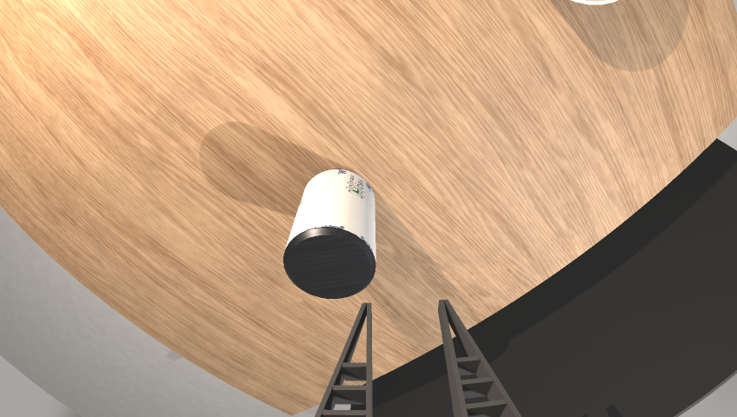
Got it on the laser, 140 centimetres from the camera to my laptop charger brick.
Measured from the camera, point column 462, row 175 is 36 centimetres away.
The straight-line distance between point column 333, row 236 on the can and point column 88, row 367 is 277.9 centimetres.
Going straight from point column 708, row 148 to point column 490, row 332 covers 57 centimetres.
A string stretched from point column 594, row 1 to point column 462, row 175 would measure 21.2 centimetres.
